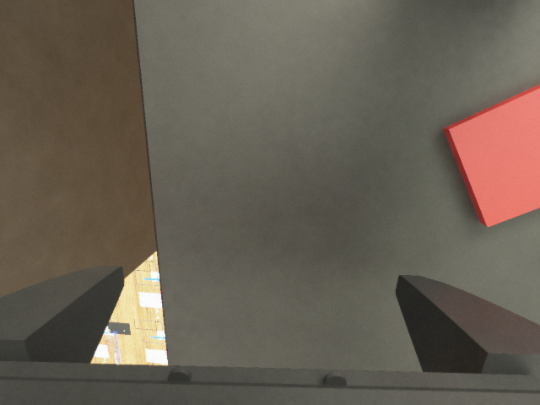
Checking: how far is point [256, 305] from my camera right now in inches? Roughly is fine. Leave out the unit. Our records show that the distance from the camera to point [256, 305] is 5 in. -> 5
